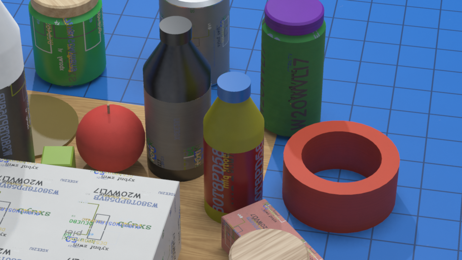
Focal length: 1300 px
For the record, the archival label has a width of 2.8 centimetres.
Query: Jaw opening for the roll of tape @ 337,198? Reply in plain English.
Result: It's about 10.7 centimetres across.
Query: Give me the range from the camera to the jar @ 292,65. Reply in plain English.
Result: Approximately 126.1 centimetres.
